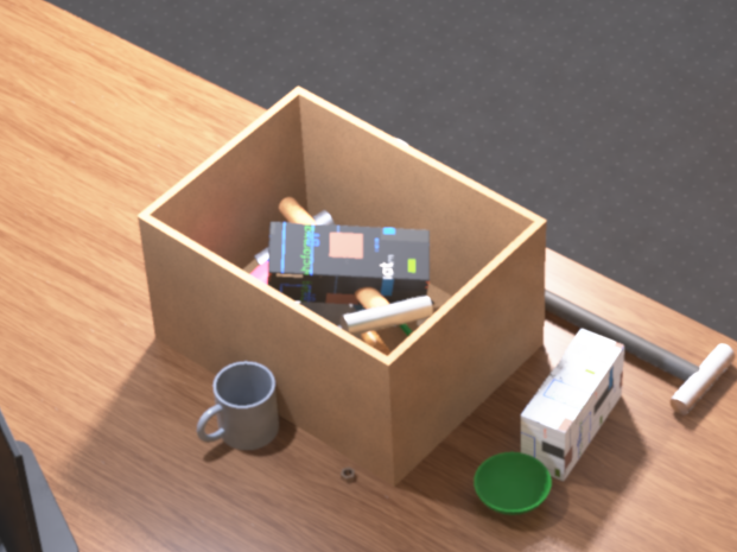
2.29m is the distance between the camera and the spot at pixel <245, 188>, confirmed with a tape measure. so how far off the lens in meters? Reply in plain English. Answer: Along the camera's viewing axis, the spot at pixel <245, 188> is 2.29m out.
